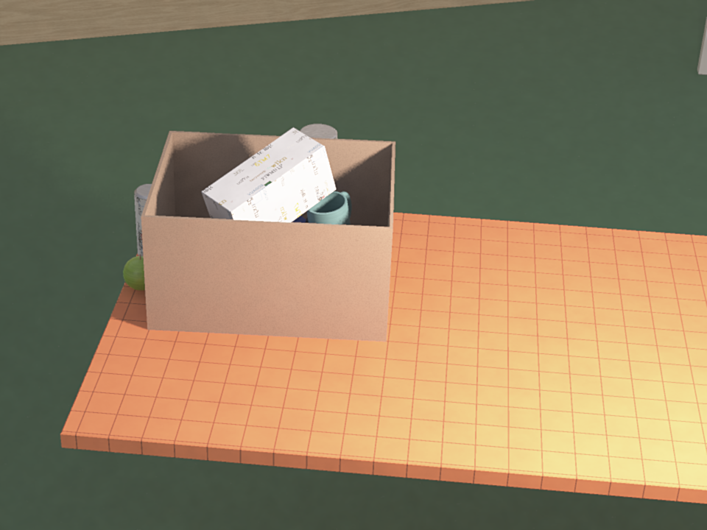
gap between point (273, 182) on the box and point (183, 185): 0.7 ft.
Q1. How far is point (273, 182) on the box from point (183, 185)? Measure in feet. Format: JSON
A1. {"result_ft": 0.7}

